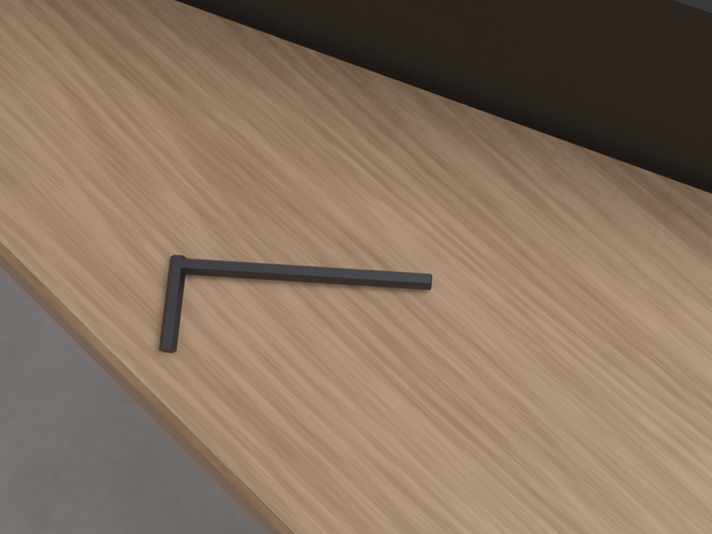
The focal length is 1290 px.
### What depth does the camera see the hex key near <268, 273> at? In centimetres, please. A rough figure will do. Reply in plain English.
Close to 33 cm.

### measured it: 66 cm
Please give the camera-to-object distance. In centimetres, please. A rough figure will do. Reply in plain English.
It's 66 cm away.

